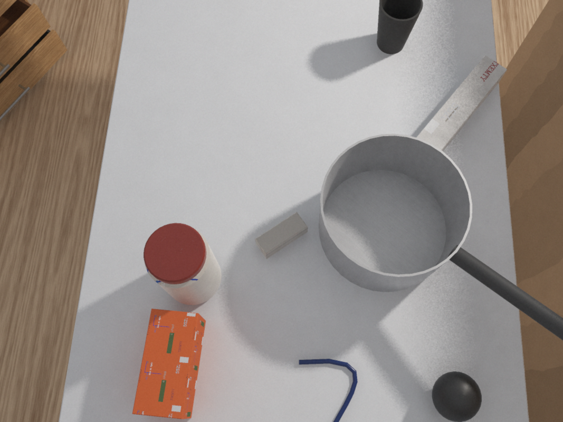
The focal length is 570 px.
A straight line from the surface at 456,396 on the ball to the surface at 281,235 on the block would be 317 millimeters long.
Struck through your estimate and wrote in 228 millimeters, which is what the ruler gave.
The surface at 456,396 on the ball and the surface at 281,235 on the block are 228 millimeters apart.
